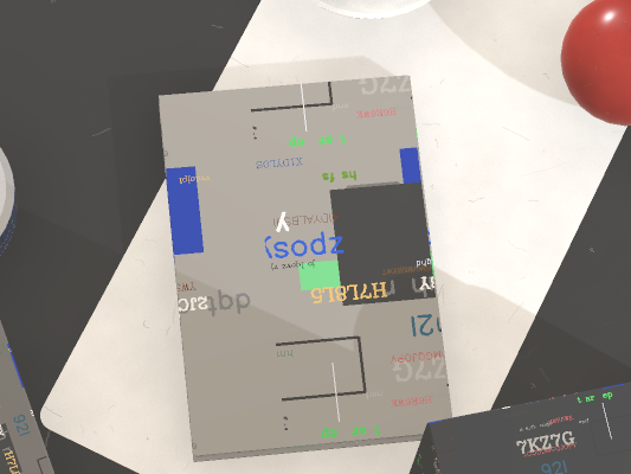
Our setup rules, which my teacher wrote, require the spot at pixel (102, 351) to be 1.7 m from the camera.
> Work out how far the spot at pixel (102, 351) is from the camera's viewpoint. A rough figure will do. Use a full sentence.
The scene depth at the spot at pixel (102, 351) is 1.5 m.
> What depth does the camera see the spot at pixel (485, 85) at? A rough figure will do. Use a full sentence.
The camera sees the spot at pixel (485, 85) at a depth of 1.5 m.
